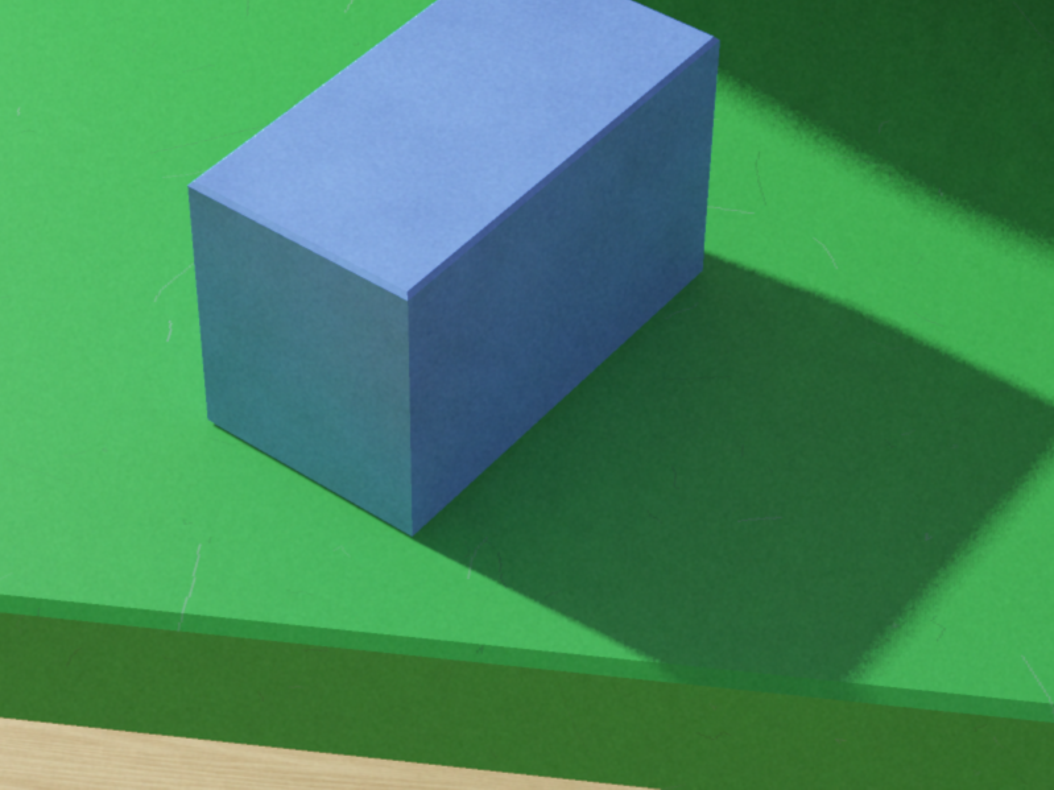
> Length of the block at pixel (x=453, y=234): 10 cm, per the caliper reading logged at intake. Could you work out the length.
10 cm
